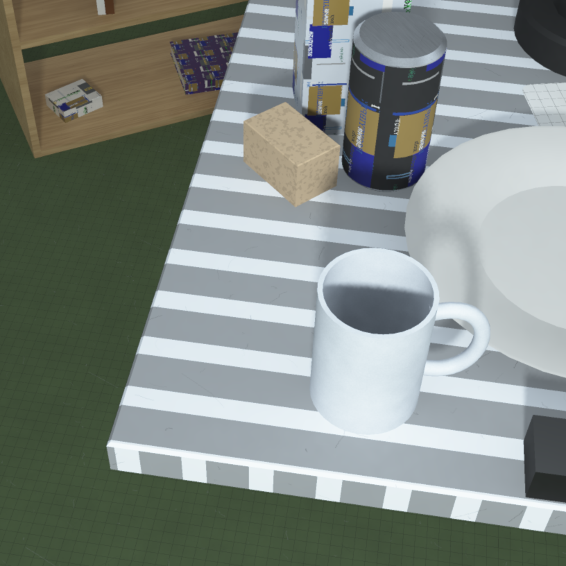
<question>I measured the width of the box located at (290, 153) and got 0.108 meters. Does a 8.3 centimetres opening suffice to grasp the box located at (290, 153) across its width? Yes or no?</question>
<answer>No.</answer>
